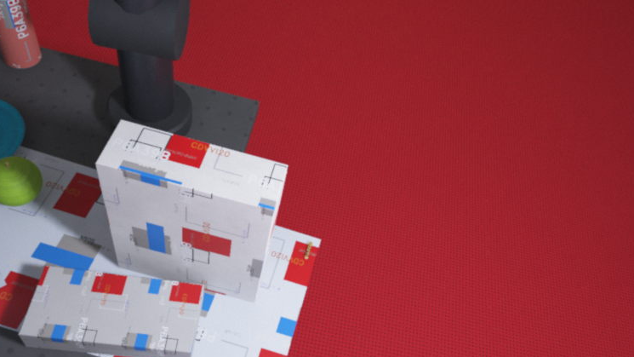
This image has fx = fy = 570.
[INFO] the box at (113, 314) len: 18.5 cm
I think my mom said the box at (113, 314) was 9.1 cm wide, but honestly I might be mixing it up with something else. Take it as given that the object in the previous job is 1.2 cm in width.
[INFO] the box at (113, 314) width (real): 9 cm
